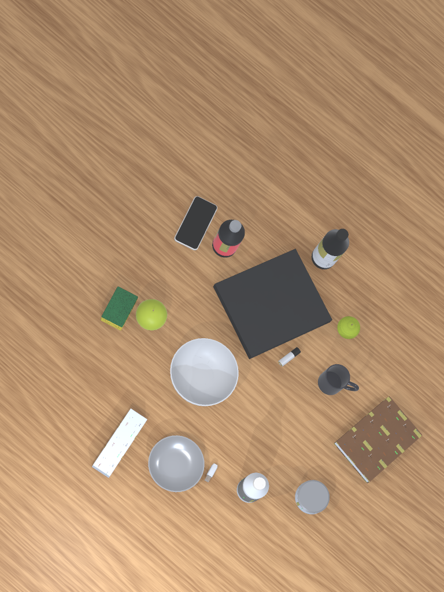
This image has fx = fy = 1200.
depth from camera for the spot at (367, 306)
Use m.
3.29 metres
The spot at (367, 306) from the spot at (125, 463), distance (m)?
0.79 metres
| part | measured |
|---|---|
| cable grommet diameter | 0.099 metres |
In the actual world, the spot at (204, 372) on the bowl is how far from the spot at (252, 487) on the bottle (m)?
0.35 metres
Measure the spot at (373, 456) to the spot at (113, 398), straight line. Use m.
0.7 metres
